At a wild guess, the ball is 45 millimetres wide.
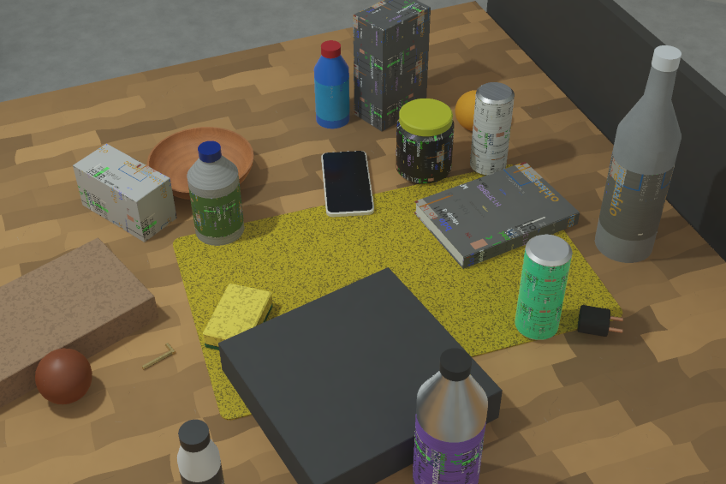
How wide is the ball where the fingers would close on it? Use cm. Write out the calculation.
Distance ≈ 114.2 cm
Endpoints: (35, 376), (92, 376)
Apparent size = 92 - 35 = 57 px
Focal length ≈ 990 px
Actual size = distance * apparent size / focal length = 114.2 * 57 / 990 = 6.6 cm
